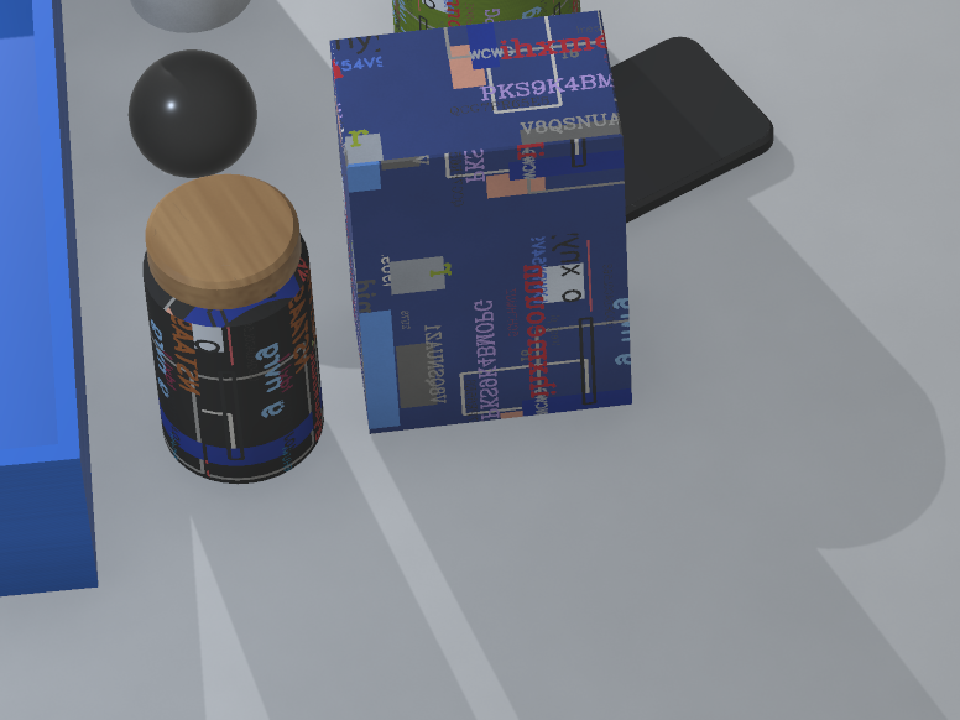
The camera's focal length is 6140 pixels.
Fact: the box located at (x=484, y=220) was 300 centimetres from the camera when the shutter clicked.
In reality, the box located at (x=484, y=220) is 14 centimetres wide.
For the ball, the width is 7 centimetres.
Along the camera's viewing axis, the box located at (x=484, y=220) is 300 centimetres out.
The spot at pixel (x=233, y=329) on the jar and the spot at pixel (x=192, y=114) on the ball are 22 centimetres apart.
